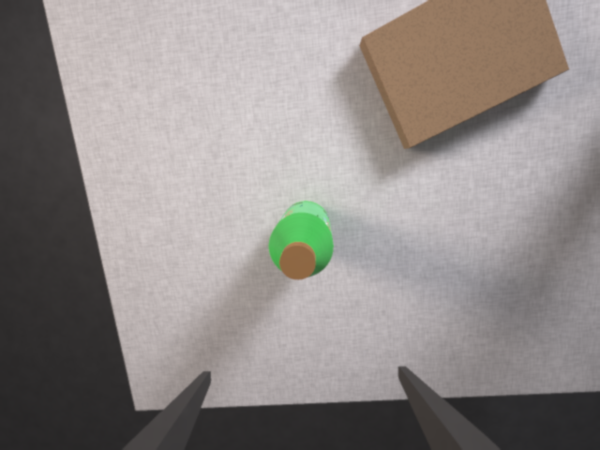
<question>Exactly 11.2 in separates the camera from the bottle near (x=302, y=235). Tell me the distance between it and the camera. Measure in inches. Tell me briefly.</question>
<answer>I'll go with the given 11.2 in.</answer>
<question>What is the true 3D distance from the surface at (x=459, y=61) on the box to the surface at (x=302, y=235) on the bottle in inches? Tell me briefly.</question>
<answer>Straight line: 10.5 in.</answer>
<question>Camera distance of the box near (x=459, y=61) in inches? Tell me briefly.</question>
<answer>Depth: 13.8 in.</answer>
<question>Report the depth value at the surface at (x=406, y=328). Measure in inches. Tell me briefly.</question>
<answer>That's 17.5 in.</answer>
